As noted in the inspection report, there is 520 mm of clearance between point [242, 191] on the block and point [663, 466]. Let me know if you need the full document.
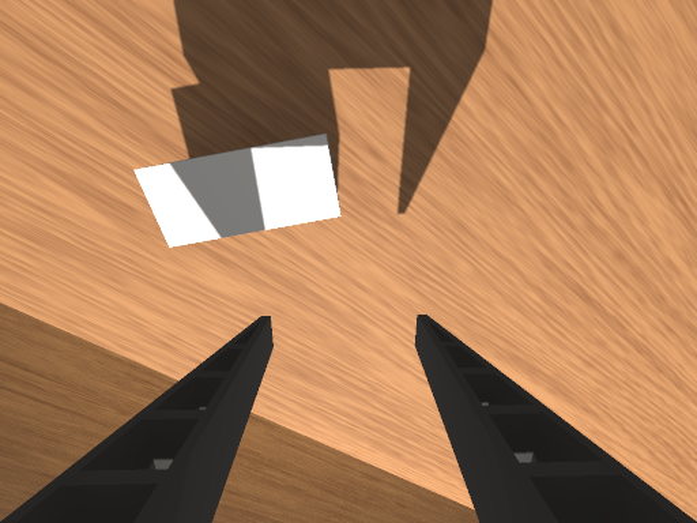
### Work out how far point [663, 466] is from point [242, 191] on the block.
520 mm

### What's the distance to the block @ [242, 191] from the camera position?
about 126 mm

